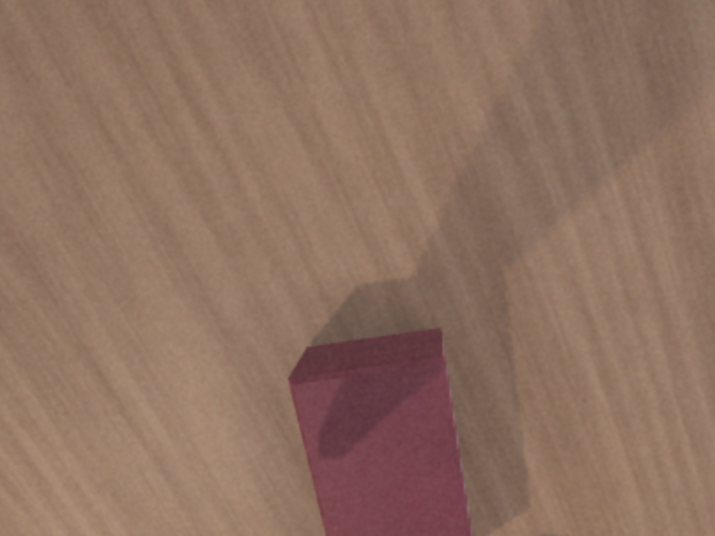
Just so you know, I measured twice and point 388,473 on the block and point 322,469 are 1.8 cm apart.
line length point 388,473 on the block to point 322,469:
1.8 cm
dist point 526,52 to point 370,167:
5.2 cm
